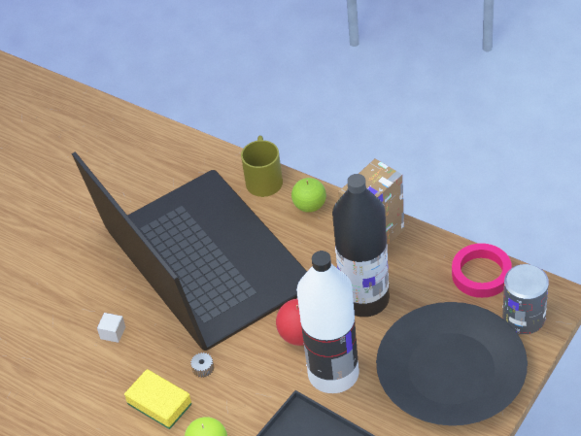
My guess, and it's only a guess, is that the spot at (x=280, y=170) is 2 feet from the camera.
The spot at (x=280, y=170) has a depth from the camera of 8.8 feet.
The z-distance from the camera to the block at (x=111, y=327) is 8.2 feet.
